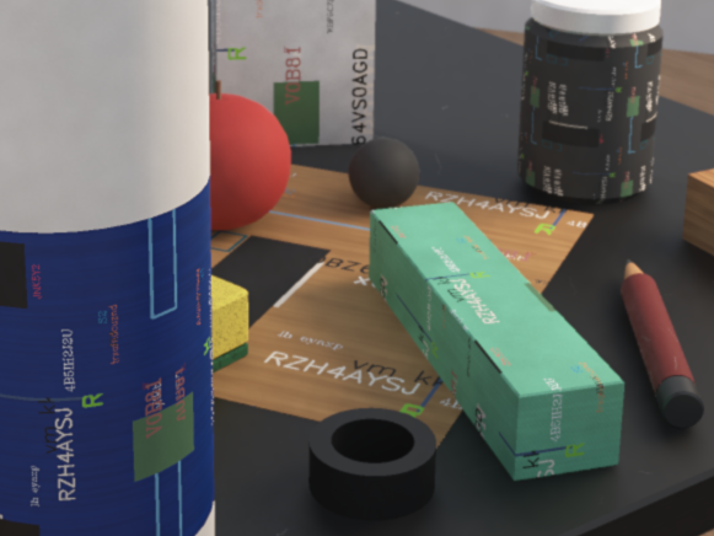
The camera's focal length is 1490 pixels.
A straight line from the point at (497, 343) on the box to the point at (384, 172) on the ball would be 22cm long.
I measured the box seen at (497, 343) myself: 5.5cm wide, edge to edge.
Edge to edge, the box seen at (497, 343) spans 5.5cm.
